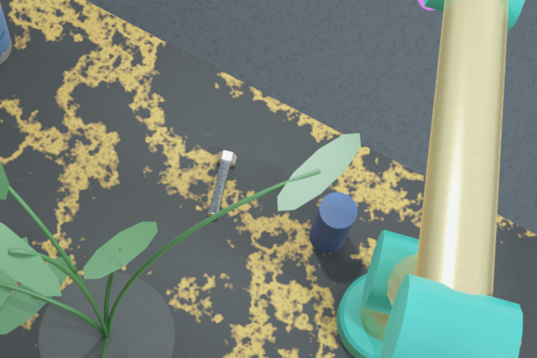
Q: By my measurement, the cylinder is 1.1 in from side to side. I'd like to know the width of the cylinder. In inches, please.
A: The width across the cylinder works out to 1.1 in.
